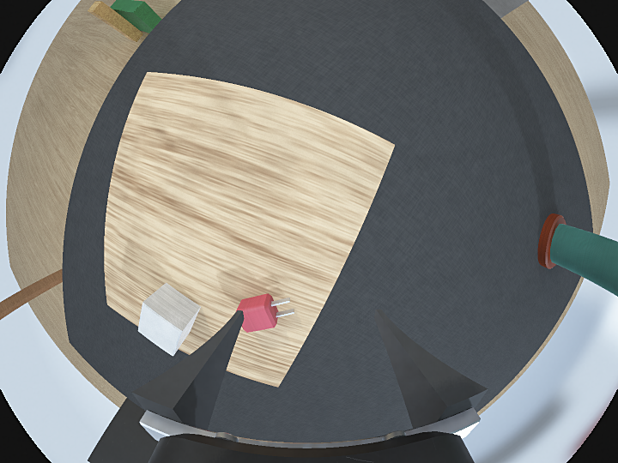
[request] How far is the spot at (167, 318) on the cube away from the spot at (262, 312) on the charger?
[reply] 3.6 inches
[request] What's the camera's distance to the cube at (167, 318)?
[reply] 6.1 inches
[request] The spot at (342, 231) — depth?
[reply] 7.3 inches
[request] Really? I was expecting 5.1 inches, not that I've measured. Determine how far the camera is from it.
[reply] 7.3 inches
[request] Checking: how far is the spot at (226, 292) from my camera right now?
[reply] 7.7 inches
